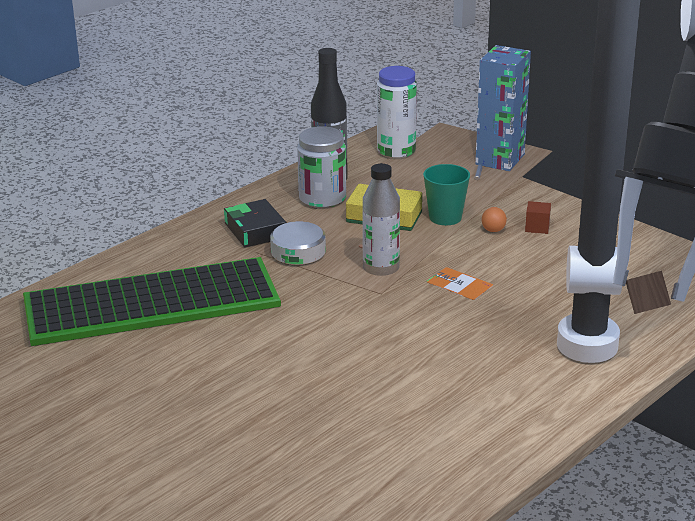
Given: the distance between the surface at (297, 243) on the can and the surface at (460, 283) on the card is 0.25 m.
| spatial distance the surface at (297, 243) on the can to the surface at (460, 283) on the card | 0.25 m |
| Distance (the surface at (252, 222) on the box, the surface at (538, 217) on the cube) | 0.44 m |
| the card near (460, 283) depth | 2 m |
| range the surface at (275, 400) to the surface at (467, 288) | 0.38 m |
